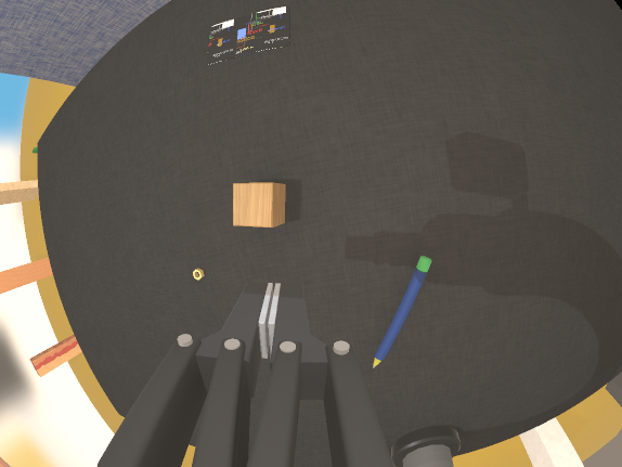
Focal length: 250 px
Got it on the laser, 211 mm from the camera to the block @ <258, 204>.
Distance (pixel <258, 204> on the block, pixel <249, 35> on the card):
215 mm
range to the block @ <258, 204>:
211 mm
